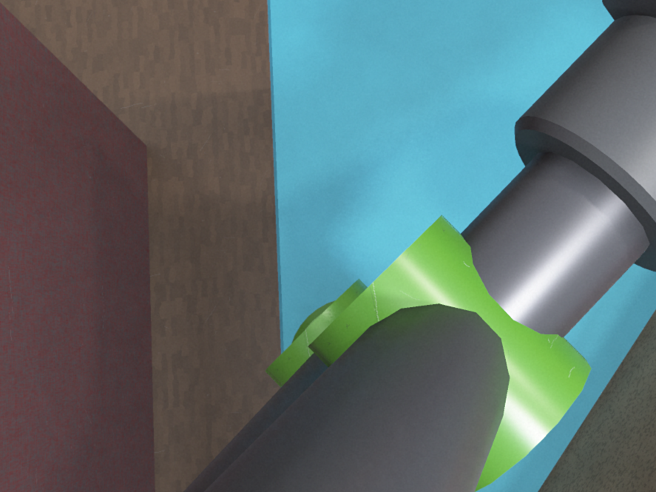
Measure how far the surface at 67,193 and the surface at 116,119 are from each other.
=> approx. 0.265m
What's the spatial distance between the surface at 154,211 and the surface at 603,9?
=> approx. 0.911m
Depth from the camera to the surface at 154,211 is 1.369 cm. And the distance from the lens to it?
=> 1.369 cm can't be right. It looks like about 1.369m.
